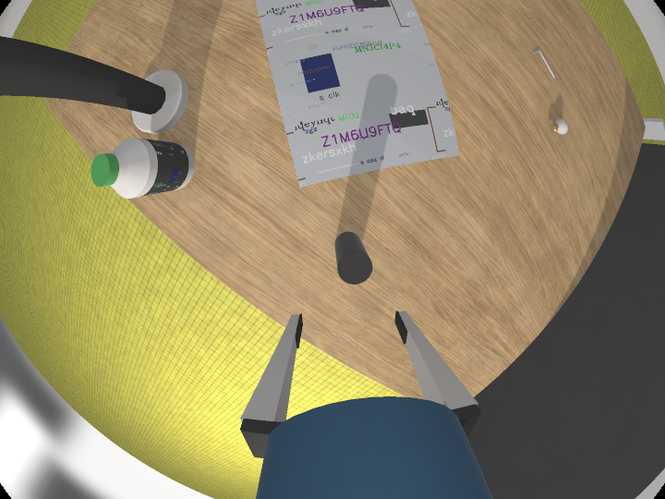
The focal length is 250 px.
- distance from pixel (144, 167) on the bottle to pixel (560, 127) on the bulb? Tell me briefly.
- approx 551 mm
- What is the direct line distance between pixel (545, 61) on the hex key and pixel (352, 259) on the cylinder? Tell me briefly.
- Just about 466 mm.
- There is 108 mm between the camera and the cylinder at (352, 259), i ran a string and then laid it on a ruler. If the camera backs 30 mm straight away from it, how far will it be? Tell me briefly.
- It works out to 138 mm.
